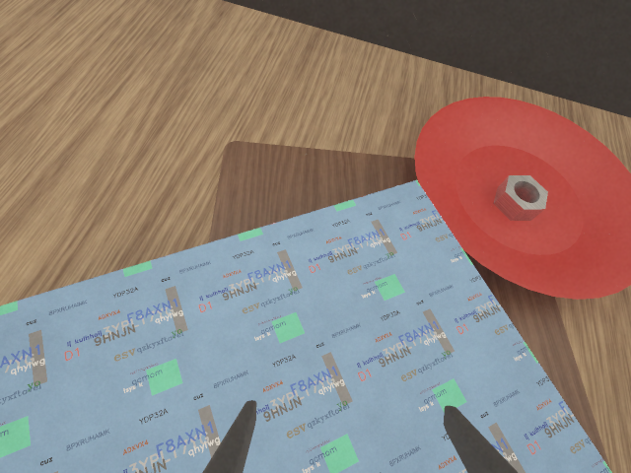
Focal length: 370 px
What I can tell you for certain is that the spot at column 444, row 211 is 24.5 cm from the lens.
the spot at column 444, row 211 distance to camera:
24.5 cm
